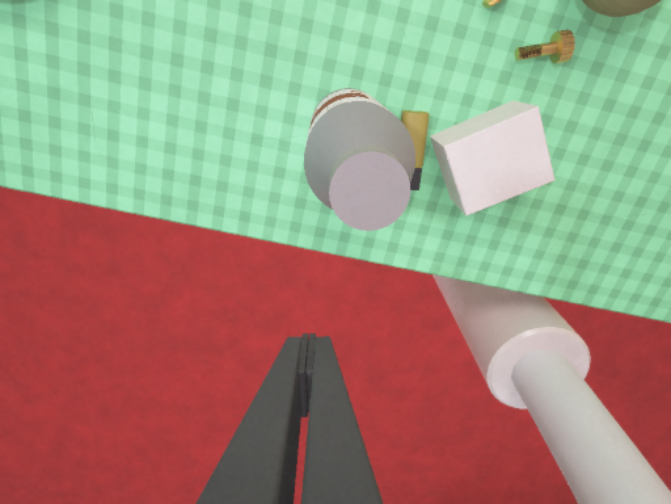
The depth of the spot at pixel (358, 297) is 1.15 m.
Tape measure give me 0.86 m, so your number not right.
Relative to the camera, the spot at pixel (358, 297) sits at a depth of 0.86 m.
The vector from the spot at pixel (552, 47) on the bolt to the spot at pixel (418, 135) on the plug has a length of 0.07 m.
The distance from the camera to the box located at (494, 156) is 0.21 m.
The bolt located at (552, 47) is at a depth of 0.21 m.
